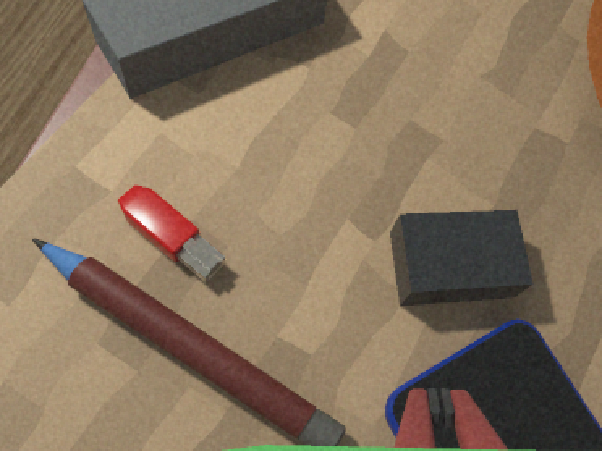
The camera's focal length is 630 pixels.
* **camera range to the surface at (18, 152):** 100 centimetres
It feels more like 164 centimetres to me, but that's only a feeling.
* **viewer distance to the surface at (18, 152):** 100 centimetres
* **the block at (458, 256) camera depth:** 25 centimetres
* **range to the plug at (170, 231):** 25 centimetres
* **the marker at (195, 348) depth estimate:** 24 centimetres
